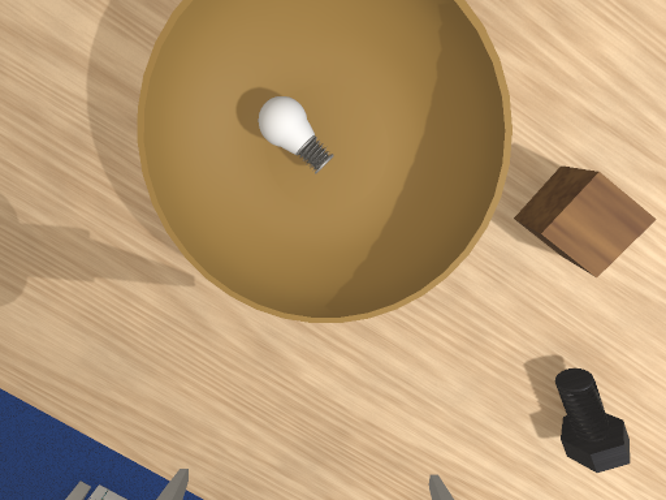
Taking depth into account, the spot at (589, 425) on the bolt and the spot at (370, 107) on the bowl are 21.2 cm apart.
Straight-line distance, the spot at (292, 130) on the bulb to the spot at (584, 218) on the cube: 14 cm.
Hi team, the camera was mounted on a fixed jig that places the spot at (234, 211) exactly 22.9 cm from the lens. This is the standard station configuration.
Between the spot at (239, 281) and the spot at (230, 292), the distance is 1 cm.
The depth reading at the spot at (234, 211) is 22.9 cm.
